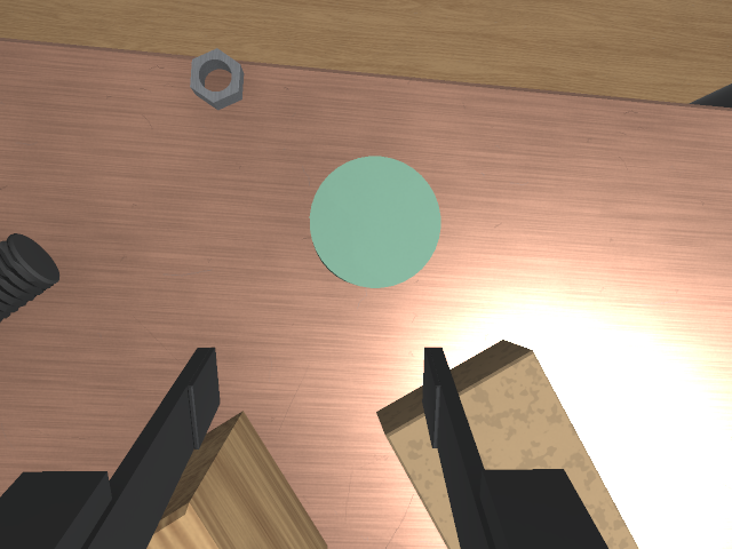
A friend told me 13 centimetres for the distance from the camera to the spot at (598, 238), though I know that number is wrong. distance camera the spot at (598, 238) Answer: 19.7 centimetres
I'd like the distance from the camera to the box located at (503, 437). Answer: 16.4 centimetres
